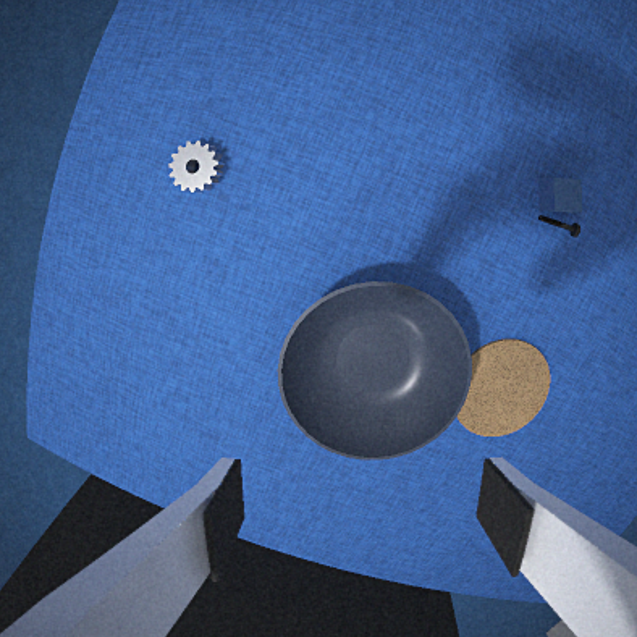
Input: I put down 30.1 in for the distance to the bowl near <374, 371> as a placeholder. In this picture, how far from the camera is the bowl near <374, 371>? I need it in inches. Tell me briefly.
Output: About 13.3 in from the camera.
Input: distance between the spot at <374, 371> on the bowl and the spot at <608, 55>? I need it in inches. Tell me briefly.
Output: It's about 14.3 in.
